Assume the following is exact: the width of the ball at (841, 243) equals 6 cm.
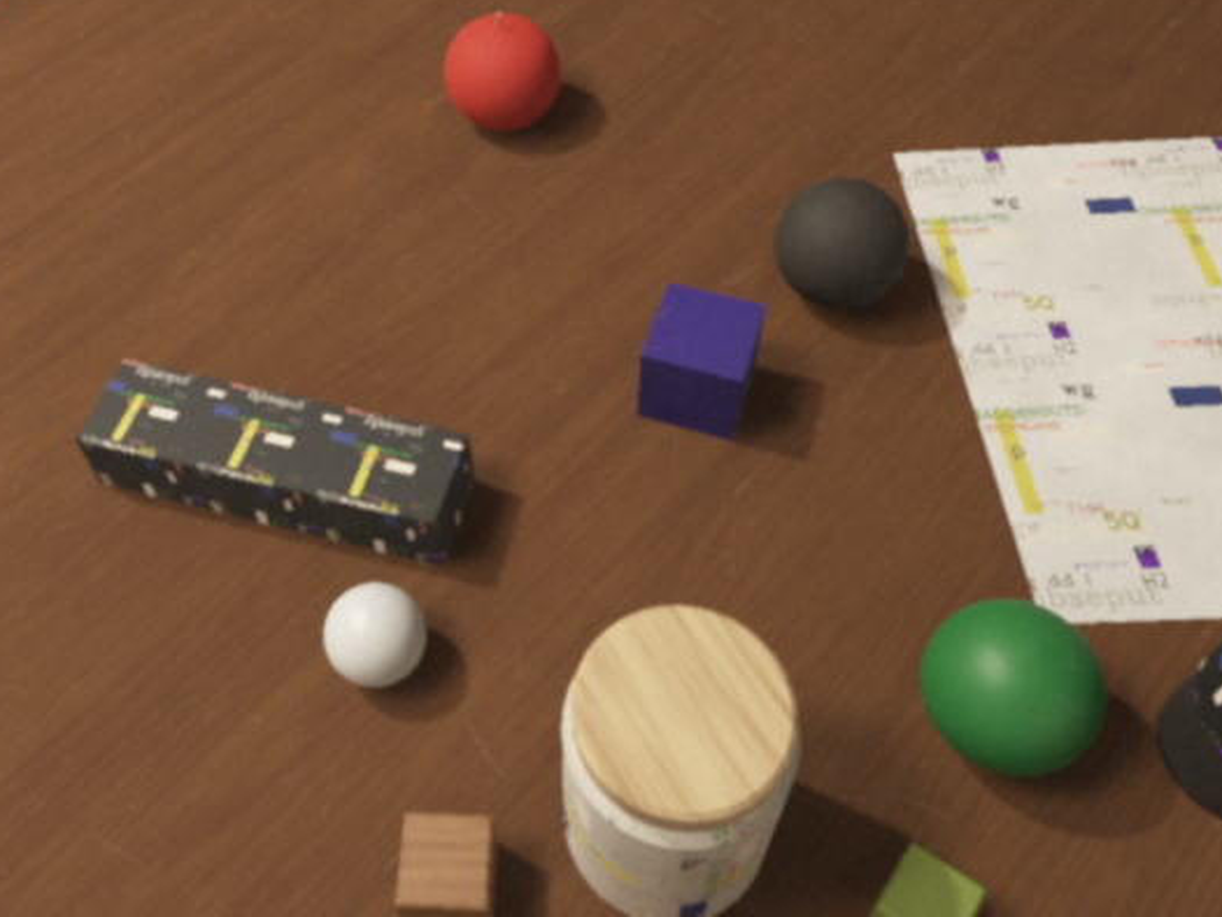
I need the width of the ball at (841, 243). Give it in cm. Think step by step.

Physical size: about 6.0 cm (your figure)
So the width is 6.0 cm.
